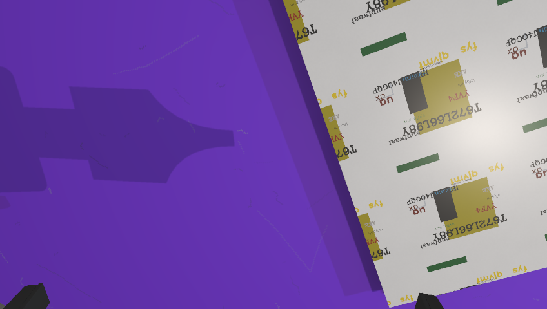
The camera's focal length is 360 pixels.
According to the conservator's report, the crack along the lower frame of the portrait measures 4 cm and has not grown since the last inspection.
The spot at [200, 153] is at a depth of 19 cm.
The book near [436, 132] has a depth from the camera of 16 cm.
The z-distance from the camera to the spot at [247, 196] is 19 cm.
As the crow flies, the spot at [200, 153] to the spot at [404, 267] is 12 cm.
